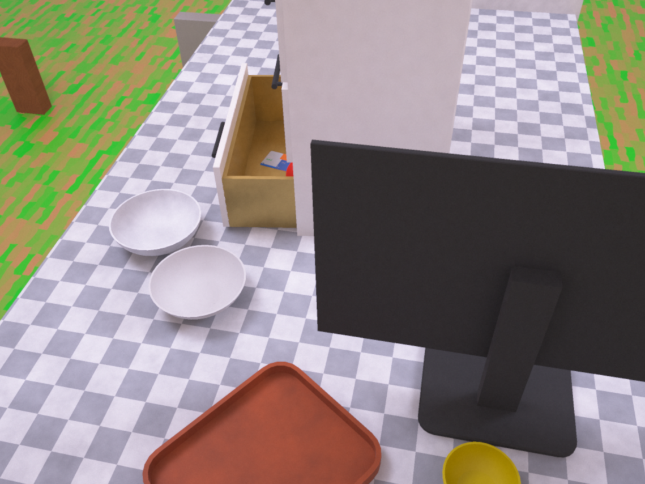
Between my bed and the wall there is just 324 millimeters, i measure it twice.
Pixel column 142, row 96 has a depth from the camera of 3313 millimeters.
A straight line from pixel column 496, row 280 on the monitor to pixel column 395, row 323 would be 161 millimeters long.
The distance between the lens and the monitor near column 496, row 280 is 770 millimeters.
